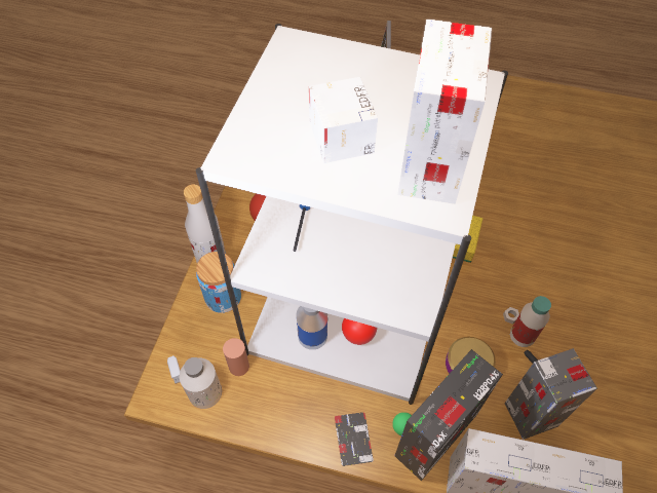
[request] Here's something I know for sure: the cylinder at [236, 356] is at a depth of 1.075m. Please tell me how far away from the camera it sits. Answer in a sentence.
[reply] The camera depth at the cylinder at [236, 356] is 1.075m.
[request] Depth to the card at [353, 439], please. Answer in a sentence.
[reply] The camera sees the card at [353, 439] at a depth of 1.081m.
